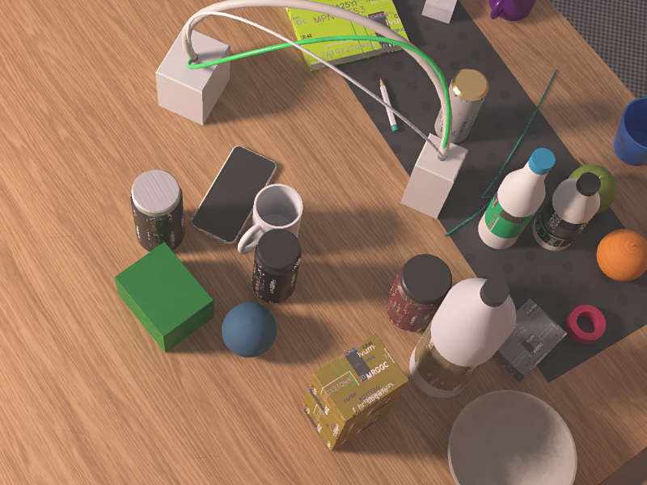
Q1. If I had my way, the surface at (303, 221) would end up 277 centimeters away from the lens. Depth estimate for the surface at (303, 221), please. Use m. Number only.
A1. 1.52

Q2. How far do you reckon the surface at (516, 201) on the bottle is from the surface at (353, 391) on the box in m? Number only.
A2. 0.35

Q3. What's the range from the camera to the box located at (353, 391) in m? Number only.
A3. 1.25

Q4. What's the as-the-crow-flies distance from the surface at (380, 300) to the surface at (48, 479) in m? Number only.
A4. 0.51

